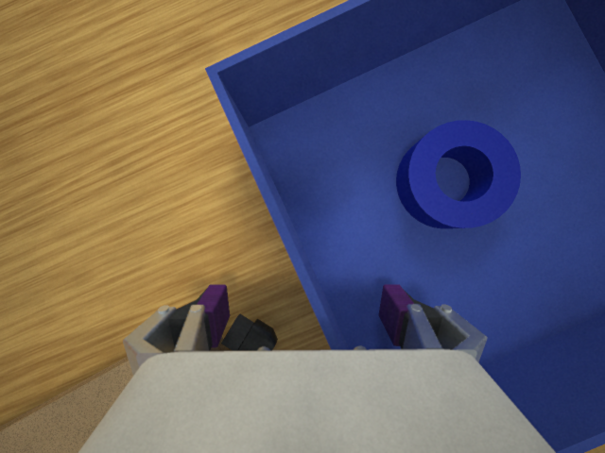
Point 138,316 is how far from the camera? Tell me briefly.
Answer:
152 mm.
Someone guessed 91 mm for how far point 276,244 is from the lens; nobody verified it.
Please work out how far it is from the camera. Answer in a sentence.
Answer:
It's about 150 mm away.
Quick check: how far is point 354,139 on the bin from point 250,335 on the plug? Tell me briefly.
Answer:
About 142 mm.
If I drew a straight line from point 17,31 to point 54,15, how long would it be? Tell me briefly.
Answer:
Around 30 mm.
